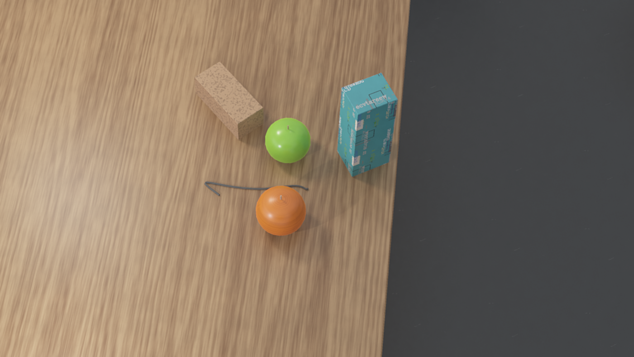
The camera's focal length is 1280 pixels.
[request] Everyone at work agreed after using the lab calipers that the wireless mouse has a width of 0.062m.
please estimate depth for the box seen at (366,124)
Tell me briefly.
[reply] Roughly 2.1m.
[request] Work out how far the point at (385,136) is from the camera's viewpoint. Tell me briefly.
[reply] Maybe 2.2m.
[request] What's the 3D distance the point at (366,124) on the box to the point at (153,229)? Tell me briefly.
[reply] ~0.4m
